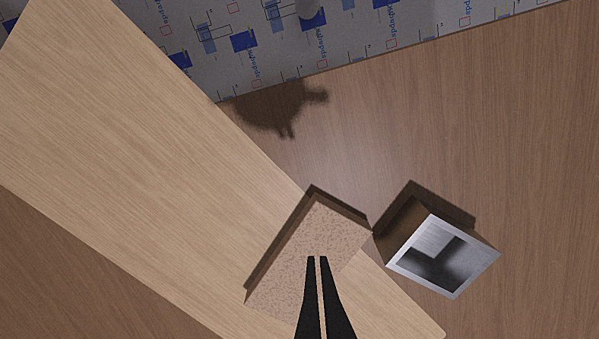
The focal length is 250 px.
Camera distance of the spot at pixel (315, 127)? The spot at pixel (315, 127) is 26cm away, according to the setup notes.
26cm
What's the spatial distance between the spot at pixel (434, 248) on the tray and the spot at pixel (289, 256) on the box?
17.9cm
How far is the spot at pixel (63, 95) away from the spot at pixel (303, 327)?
31.4cm
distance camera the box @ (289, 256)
28.6cm
